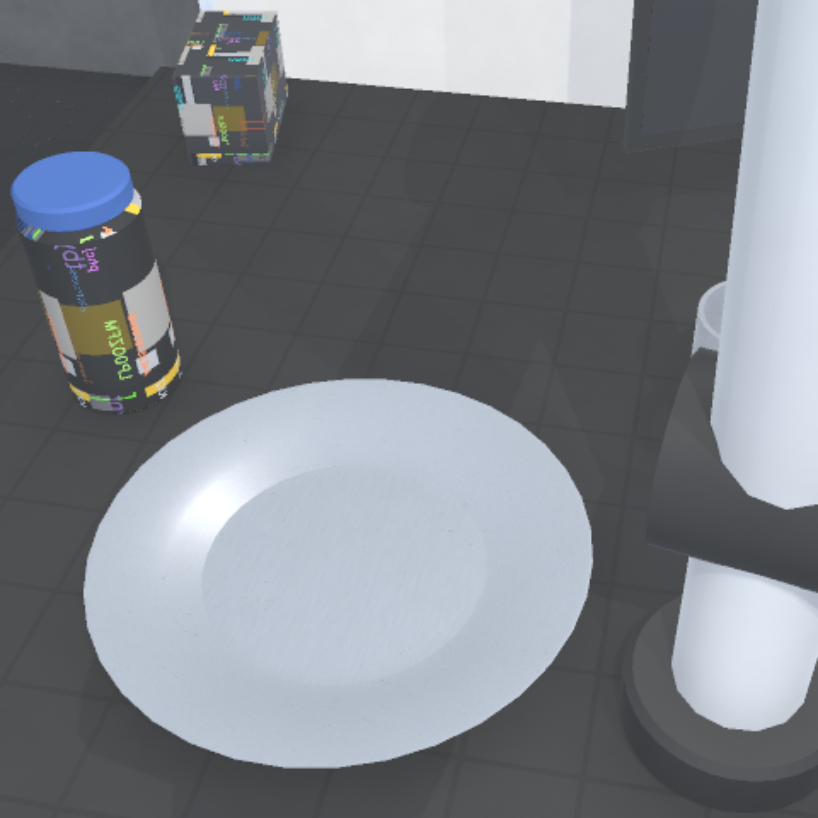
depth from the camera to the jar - 64.7 centimeters.
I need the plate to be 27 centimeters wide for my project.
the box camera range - 89 centimeters.
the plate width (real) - 25.9 centimeters.
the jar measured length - 15.5 centimeters.
